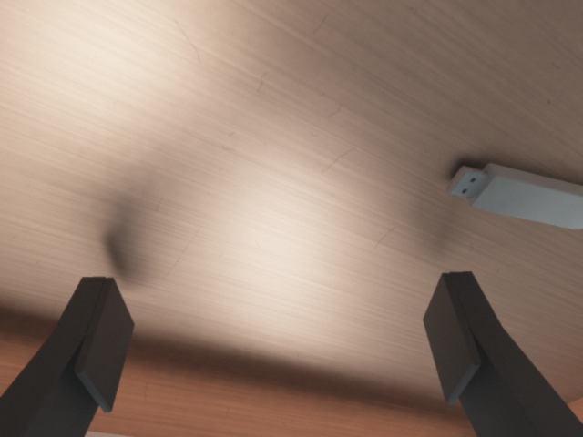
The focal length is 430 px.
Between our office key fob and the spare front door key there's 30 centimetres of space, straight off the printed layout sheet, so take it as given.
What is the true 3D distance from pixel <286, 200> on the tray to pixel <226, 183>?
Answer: 1.6 centimetres
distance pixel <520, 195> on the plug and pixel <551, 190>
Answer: 0.8 centimetres
